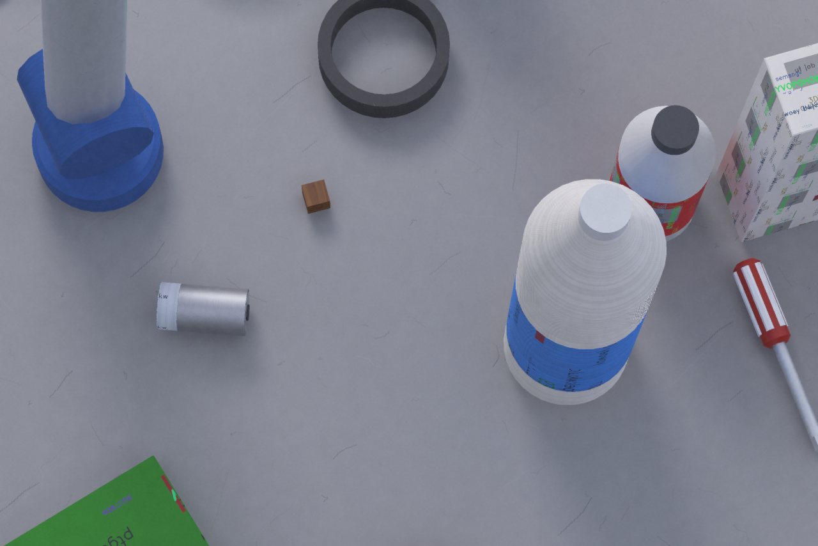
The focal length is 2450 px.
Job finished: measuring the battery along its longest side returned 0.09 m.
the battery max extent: 0.09 m.
